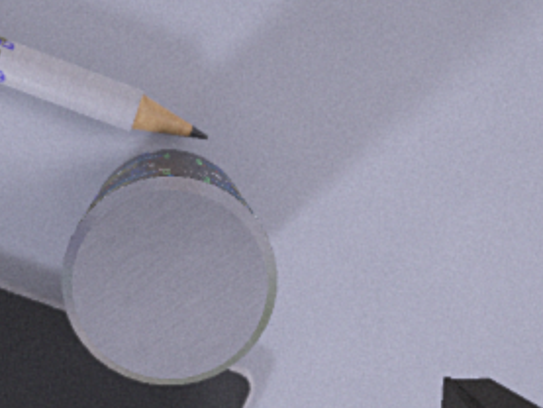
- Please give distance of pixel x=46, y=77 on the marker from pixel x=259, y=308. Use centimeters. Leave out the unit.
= 14.5
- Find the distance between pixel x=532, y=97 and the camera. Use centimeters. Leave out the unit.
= 36.8
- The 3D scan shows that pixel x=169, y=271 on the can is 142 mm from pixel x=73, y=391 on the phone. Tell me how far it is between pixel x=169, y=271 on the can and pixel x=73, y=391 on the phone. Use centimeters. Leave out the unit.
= 14.2
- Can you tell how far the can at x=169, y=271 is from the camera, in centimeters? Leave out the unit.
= 24.5
